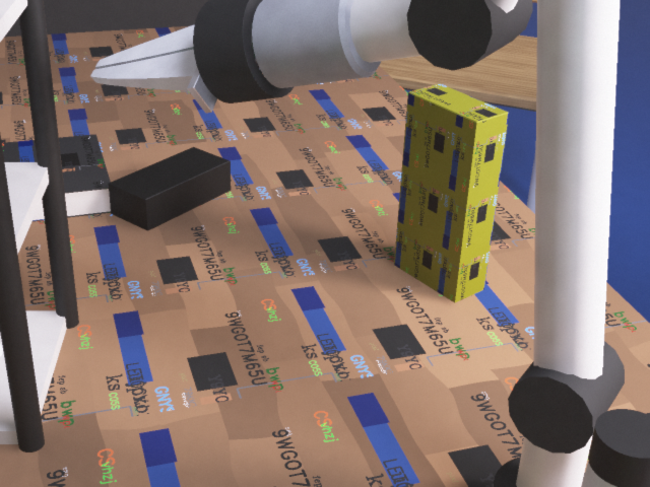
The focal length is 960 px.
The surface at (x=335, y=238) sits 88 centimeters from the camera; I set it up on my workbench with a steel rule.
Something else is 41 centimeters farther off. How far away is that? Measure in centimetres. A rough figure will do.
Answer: 129
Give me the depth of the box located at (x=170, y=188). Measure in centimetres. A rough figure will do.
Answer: 88
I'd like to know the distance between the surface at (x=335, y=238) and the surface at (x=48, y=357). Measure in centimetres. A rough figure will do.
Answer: 29
